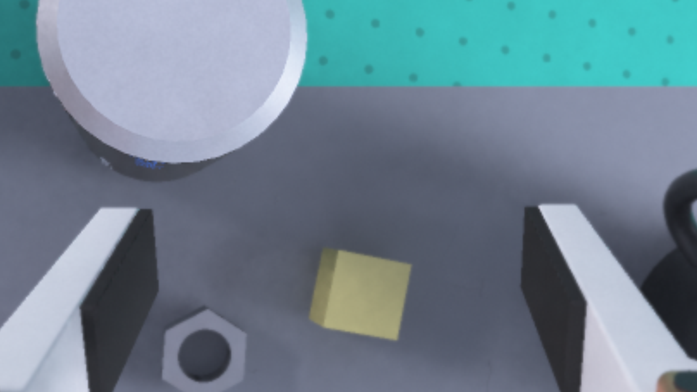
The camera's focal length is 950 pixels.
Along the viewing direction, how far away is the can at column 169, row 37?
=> About 186 mm
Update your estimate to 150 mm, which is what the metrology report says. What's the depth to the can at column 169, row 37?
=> 150 mm
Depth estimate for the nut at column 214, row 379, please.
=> About 248 mm
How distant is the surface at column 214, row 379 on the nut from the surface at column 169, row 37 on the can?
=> About 122 mm
